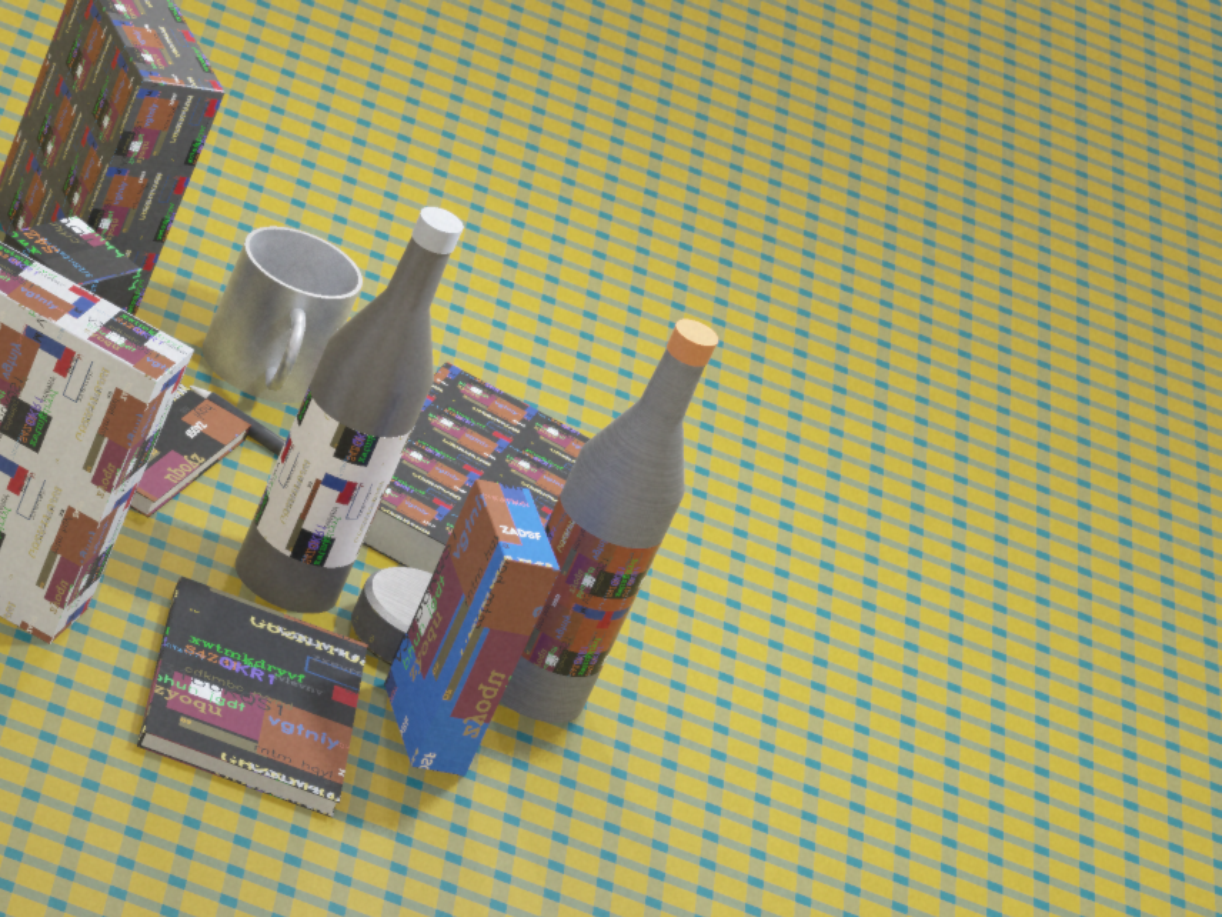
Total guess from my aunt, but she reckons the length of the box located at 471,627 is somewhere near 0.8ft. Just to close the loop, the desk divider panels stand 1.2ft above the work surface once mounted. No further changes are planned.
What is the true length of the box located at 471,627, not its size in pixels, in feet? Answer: 0.6ft
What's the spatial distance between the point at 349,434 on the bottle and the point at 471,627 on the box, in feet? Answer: 0.6ft
